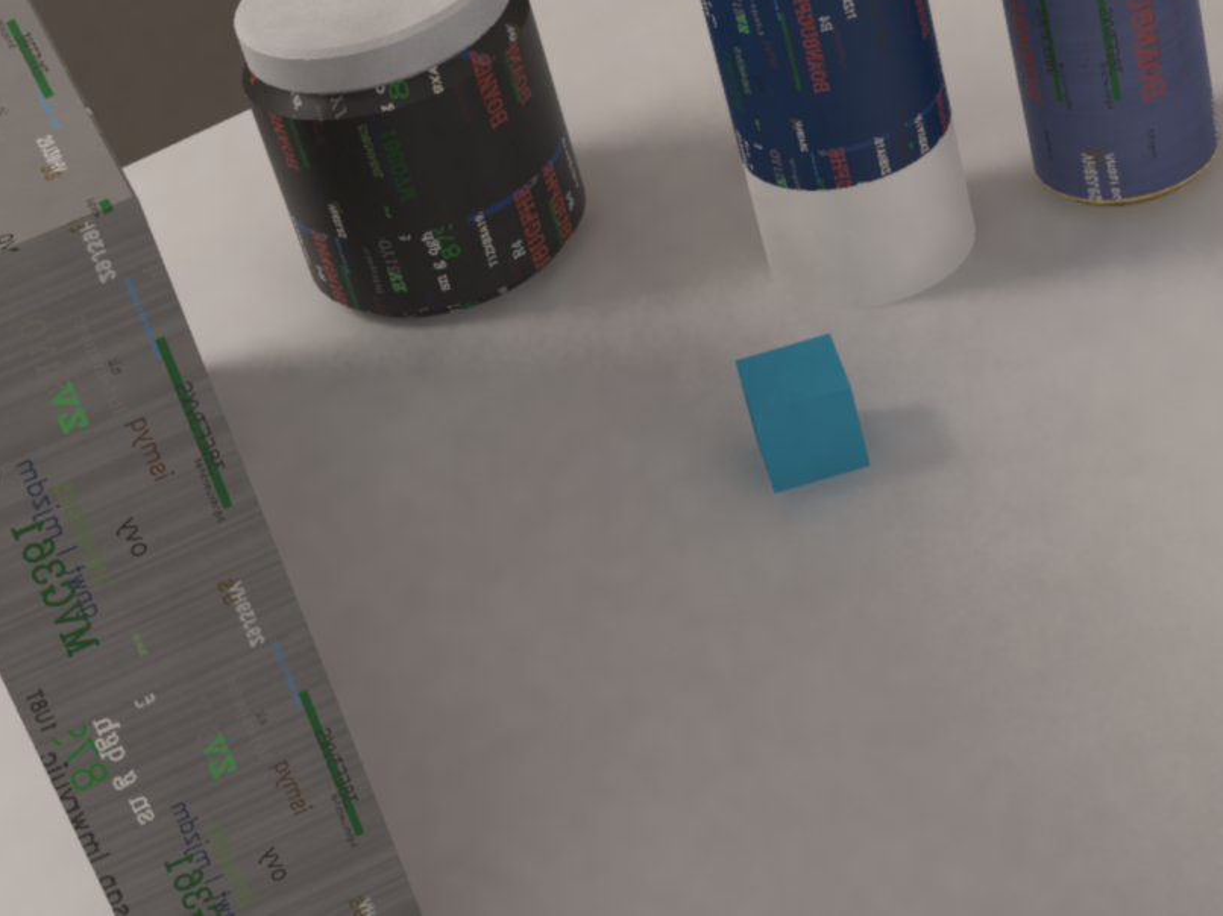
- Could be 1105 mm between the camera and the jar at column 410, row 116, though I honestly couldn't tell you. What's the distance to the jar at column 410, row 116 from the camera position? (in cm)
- 81.6cm
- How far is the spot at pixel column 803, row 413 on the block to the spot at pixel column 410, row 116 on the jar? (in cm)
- 15.4cm
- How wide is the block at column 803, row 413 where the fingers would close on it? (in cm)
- 2.7cm
